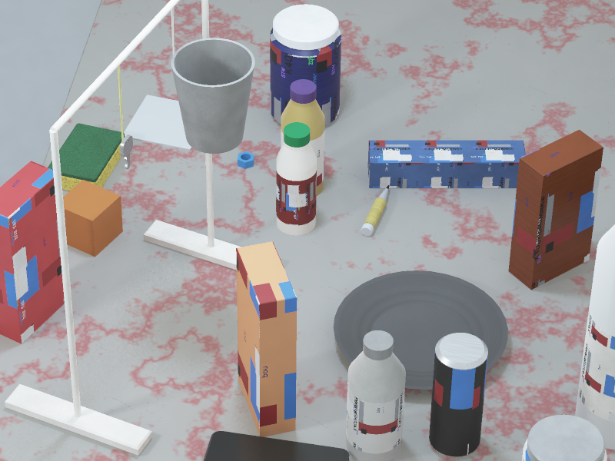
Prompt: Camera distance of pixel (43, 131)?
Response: 12.8 ft

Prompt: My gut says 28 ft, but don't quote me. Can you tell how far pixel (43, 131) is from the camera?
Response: 12.8 ft

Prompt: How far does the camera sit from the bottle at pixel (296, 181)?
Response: 7.8 ft

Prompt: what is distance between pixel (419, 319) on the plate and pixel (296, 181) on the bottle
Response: 0.7 ft

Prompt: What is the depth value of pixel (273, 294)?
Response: 6.8 ft

